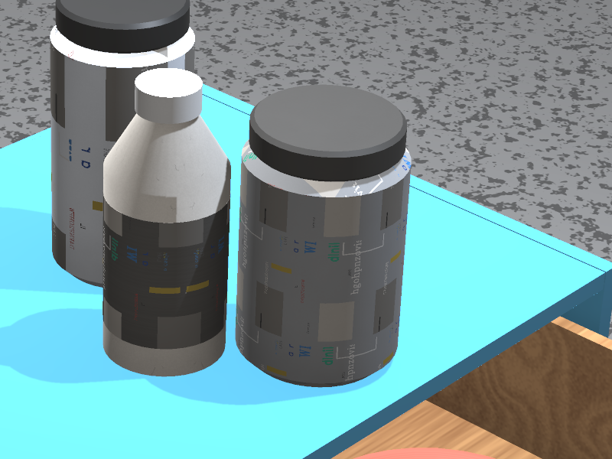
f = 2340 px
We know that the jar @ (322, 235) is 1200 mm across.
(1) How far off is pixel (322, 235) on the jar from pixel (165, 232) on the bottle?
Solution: 71 mm
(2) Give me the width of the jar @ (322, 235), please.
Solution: 1200 mm can't be right. It looks like about 76 mm.
